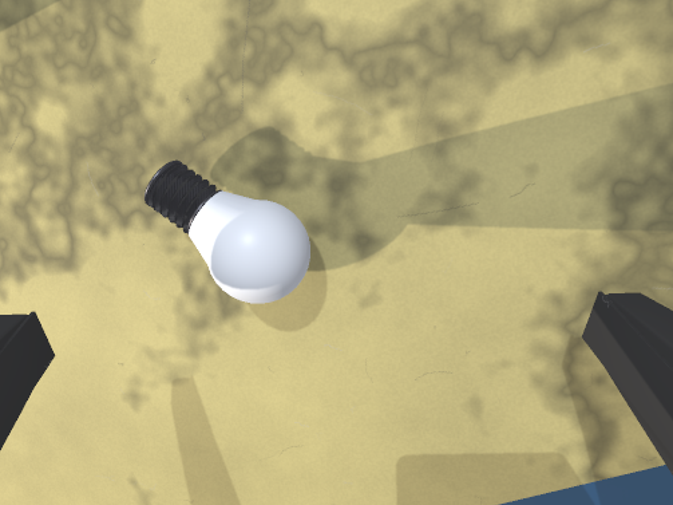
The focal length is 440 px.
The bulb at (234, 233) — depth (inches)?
3.8
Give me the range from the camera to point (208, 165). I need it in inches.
4.7
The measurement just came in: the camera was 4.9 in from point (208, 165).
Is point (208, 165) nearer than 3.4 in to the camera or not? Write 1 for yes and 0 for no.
0
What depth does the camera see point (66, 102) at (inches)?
5
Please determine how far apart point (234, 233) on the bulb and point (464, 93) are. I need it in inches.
2.6
